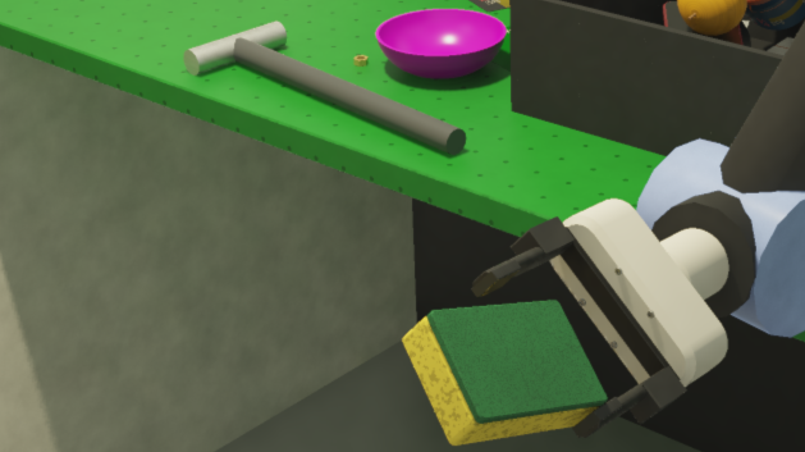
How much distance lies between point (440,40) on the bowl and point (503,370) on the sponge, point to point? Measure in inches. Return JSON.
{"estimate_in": 34.4}
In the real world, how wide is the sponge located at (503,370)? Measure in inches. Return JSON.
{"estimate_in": 3}
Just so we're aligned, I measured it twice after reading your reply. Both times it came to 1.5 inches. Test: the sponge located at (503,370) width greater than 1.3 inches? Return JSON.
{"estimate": true}
